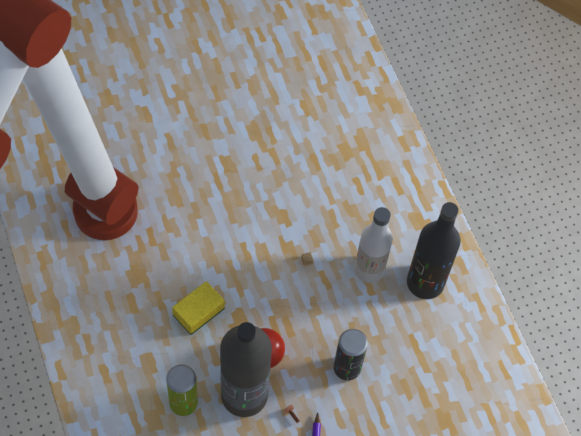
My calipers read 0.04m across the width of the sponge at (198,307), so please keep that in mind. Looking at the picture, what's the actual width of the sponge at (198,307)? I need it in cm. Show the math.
Actual size = 4.0 cm, as given
No estimate is needed, so the answer is 4.0 cm.
